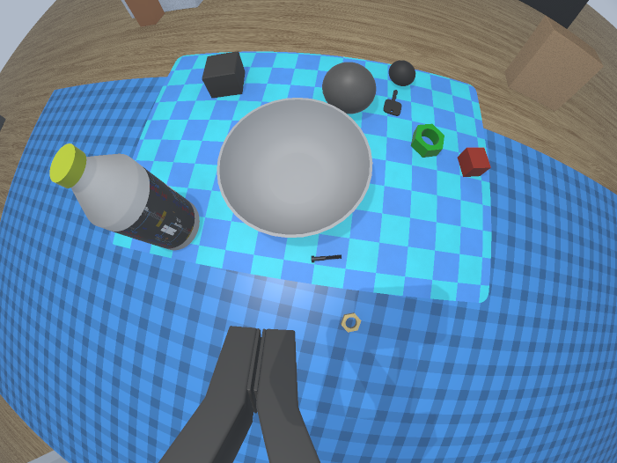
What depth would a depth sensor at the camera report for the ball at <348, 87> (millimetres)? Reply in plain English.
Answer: Along the camera's viewing axis, the ball at <348, 87> is 289 mm out.
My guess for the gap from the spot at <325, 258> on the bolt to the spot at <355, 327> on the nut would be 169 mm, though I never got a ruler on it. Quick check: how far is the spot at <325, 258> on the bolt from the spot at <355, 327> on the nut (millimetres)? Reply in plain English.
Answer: From the spot at <325, 258> on the bolt to the spot at <355, 327> on the nut it is 82 mm.
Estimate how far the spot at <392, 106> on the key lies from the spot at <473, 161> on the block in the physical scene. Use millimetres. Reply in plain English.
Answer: From the spot at <473, 161> on the block to the spot at <392, 106> on the key it is 134 mm.
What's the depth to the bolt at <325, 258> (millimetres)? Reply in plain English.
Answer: The depth of the bolt at <325, 258> is 304 mm.
